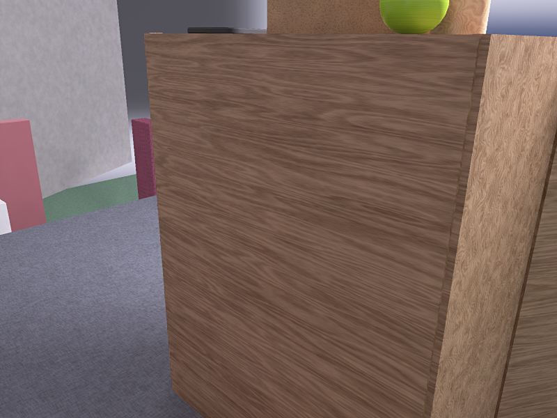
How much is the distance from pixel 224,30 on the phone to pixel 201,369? In the real scene, pixel 224,30 on the phone and pixel 201,369 are separated by 54.8cm, point to point.
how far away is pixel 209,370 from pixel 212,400 The segment joining pixel 212,400 and pixel 209,370 has a length of 6cm.
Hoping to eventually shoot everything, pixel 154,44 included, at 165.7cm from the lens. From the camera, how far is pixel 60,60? Pixel 60,60 is at a depth of 462.1cm.
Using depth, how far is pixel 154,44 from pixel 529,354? In the real scene, pixel 154,44 and pixel 529,354 are separated by 70.1cm, point to point.
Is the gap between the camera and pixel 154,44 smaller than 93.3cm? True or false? True
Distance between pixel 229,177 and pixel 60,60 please Pixel 229,177 and pixel 60,60 are 472.9cm apart.
